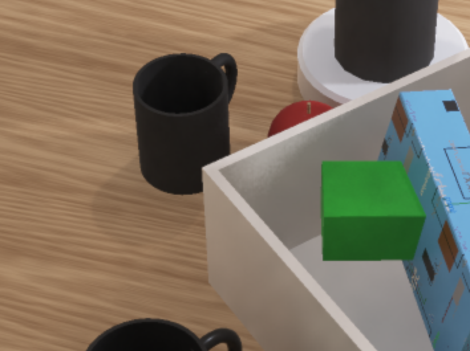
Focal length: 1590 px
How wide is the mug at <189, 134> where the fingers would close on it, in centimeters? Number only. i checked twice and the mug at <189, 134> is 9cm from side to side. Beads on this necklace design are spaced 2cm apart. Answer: 9
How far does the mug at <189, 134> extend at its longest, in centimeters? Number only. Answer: 14
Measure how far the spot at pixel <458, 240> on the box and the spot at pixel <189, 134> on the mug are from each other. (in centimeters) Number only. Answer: 36
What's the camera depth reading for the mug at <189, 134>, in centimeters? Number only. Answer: 153
